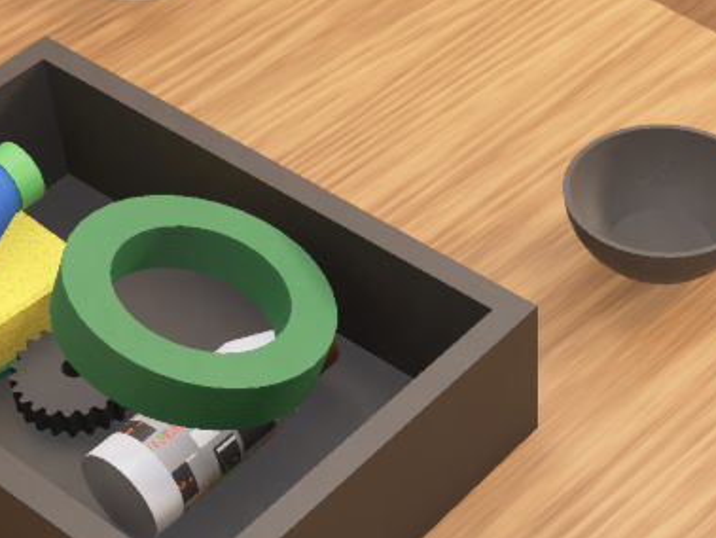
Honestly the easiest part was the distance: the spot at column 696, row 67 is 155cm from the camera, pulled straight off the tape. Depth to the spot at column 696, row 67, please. 155cm.
